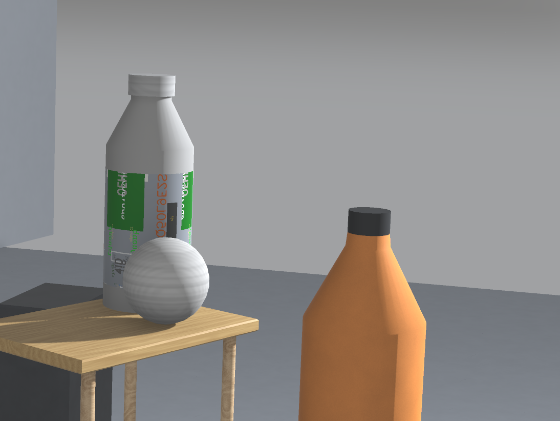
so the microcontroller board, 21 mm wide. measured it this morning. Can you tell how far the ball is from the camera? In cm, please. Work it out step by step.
Real size: about 5.2 cm
Edge pixels: (135, 250), (196, 311)
Size in the image = sqrt((196 - 135)^2 + (311 - 250)^2) = 86 px
Focal length: about 1340 px
Distance = focal length * real size / size in the image = 1340 * 5.2 / 86 = 81.0 cm
